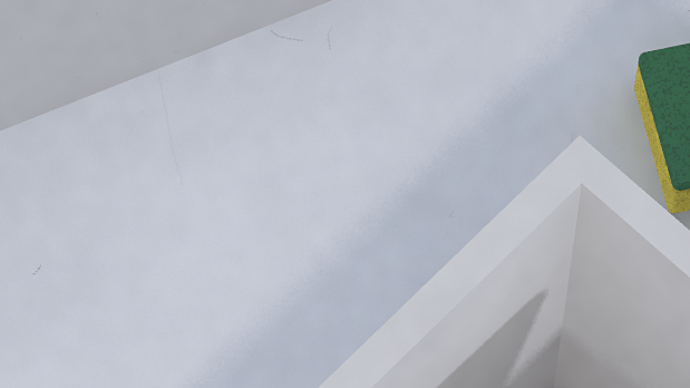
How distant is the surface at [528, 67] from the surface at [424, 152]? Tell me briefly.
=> ~5.6 centimetres
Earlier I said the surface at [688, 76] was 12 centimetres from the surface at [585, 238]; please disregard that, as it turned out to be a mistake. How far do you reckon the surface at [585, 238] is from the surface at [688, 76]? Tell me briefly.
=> They're about 20.7 centimetres apart.
